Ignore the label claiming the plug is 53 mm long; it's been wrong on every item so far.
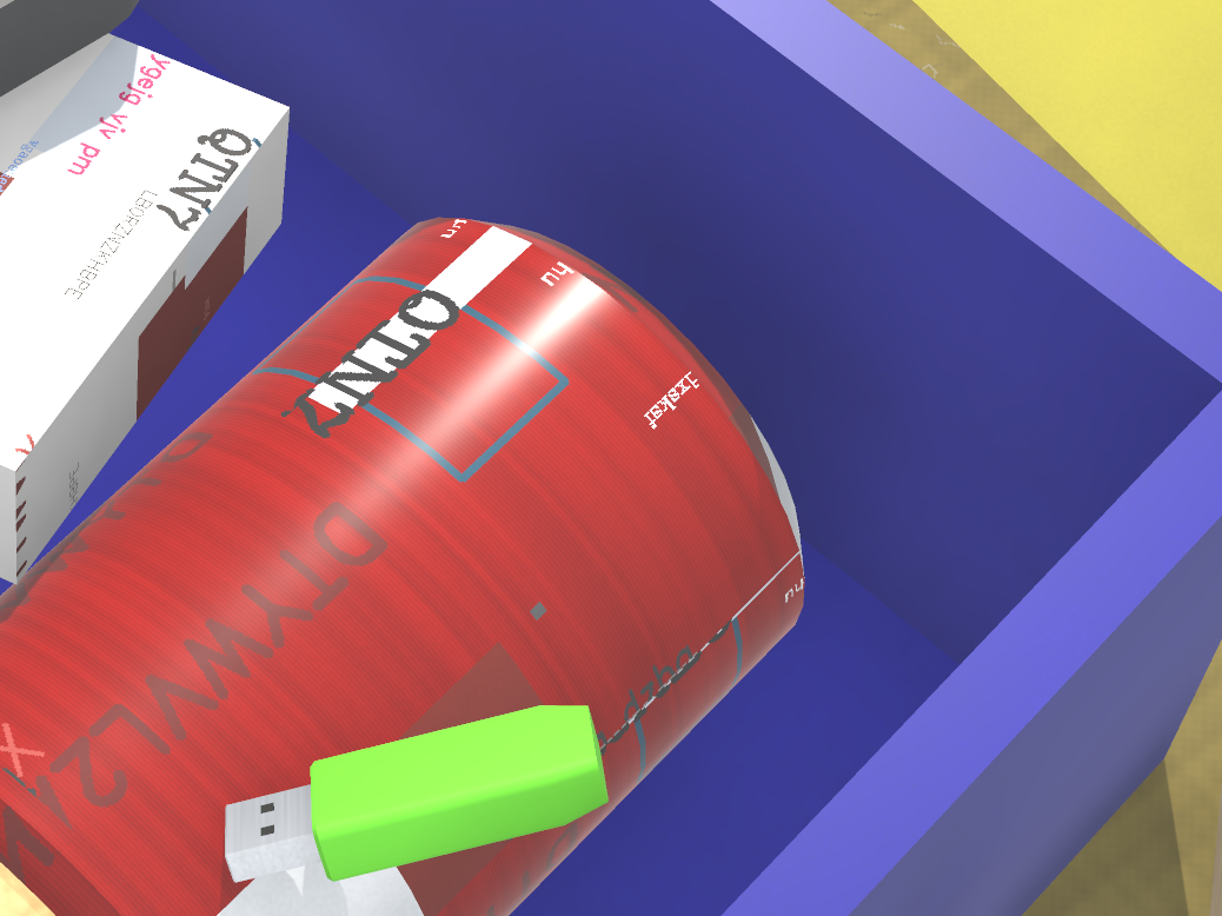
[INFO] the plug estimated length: 49 mm
